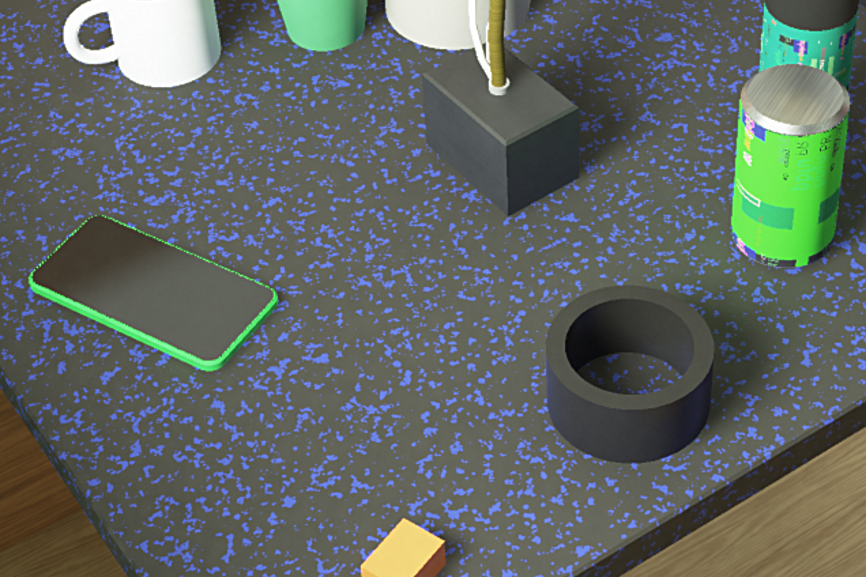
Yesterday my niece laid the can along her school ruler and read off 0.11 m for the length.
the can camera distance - 1 m.
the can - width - 0.05 m.
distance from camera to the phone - 1.05 m.
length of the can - 0.11 m.
